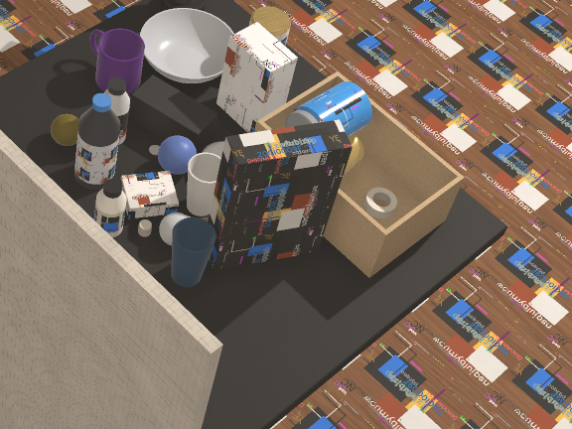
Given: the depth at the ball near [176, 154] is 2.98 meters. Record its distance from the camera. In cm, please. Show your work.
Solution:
Depth ≈ 298.0 cm (given)
There's nothing to calculate: the depth is 298.0 cm.
